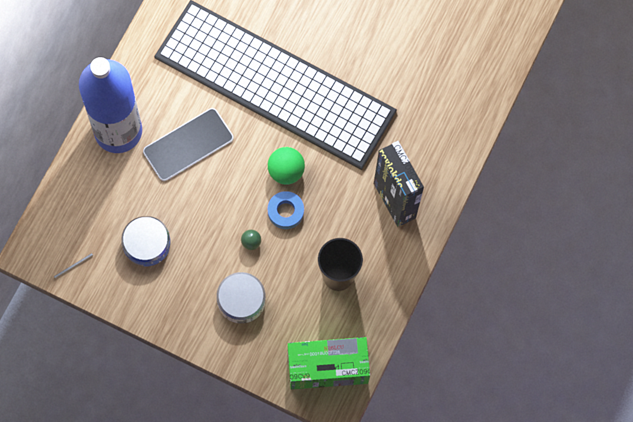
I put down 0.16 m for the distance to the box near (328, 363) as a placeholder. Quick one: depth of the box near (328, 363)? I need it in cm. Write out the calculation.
True span ≈ 13.4 cm
Endpoints: (289, 366), (368, 360)
Span in the image = √((368 − 289)² + (366 − 360)²) = 79 px
Focal length ≈ 1680 px
Depth = focal length × true span / span in the image = 1680 × 13.4 / 79 = 285.0 cm
